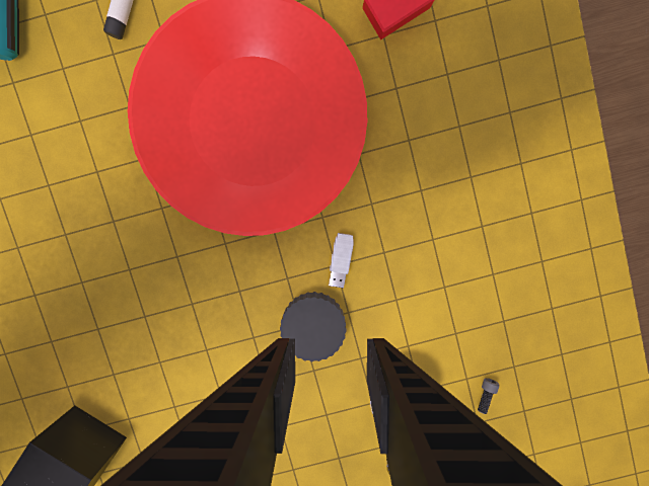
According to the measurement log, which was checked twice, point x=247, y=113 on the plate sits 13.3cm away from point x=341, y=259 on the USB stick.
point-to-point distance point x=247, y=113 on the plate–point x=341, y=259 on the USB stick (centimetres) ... 13.3
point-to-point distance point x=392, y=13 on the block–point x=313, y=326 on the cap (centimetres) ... 23.7
